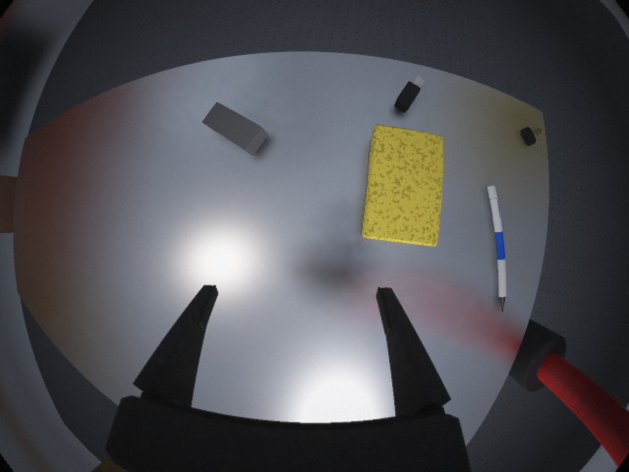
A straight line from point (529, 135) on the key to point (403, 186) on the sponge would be 20.7 centimetres long.
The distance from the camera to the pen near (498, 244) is 19.6 centimetres.
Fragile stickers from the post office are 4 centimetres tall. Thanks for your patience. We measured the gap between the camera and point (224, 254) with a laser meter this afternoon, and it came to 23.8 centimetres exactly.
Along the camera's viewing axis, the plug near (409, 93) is 19.4 centimetres out.
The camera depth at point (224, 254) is 23.8 centimetres.
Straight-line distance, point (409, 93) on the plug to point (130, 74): 173.6 centimetres.
